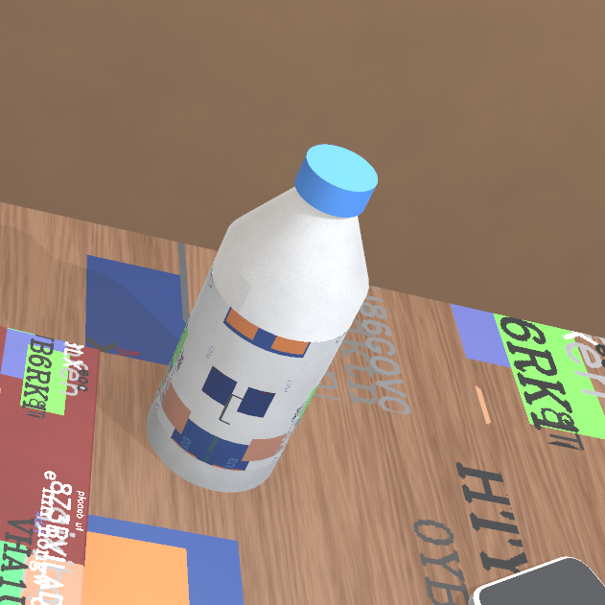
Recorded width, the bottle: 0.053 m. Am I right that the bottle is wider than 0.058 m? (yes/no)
No.
